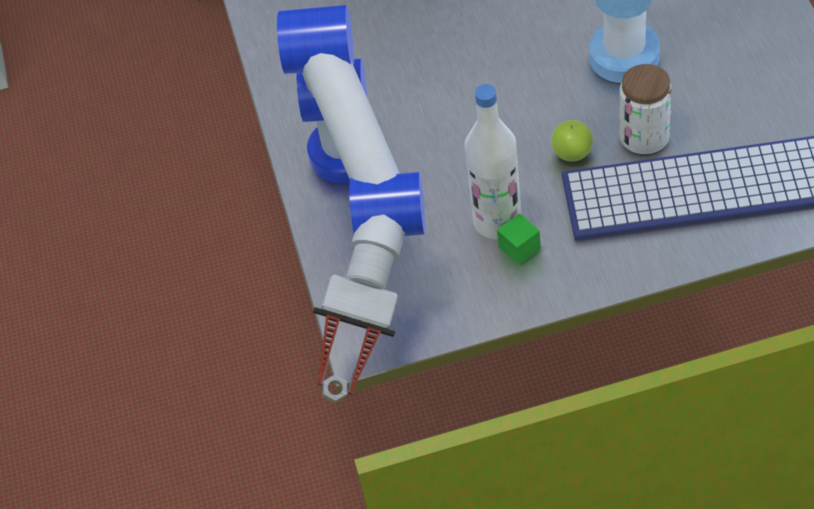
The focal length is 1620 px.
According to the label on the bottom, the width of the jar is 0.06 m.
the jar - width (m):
0.06
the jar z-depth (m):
1.91
